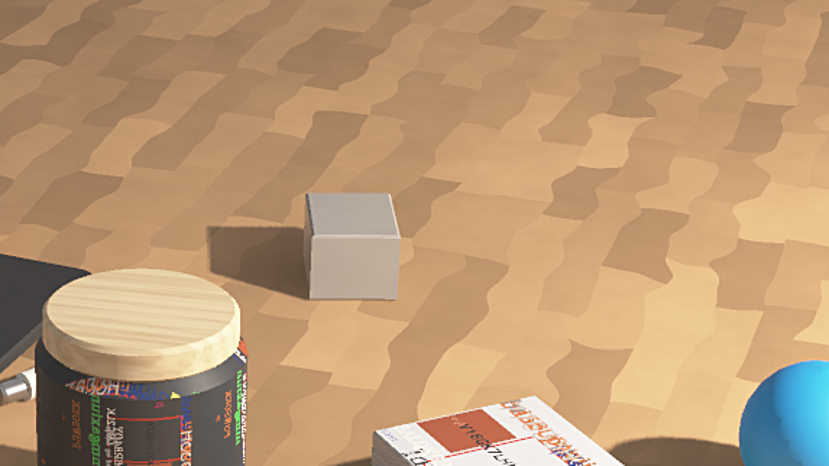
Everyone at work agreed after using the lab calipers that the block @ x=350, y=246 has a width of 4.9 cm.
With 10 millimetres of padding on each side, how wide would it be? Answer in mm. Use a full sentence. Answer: It works out to 69 millimetres.
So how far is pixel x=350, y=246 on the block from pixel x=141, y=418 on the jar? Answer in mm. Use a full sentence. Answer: Taking depth into account, pixel x=350, y=246 on the block and pixel x=141, y=418 on the jar are 295 millimetres apart.
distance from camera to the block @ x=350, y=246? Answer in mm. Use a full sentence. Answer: In camera coordinates, the block @ x=350, y=246 has a depth of 1218 millimetres.
